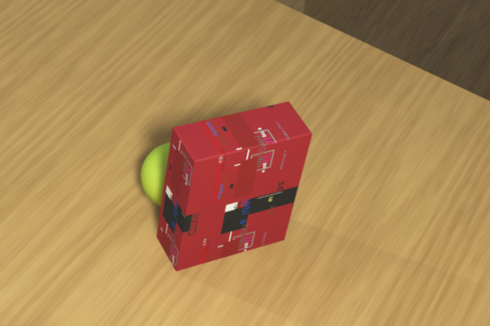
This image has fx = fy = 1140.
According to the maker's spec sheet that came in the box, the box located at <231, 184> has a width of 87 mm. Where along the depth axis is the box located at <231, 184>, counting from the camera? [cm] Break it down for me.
Real size = 8.7 cm (given)
Edges: (161, 202), (302, 170)
Apparent size = sqrt((302 - 161)^2 + (202 - 170)^2) = 145 px
Depth = focal length * real size / apparent size = 1140 * 8.7 / 145 = 68.4 cm
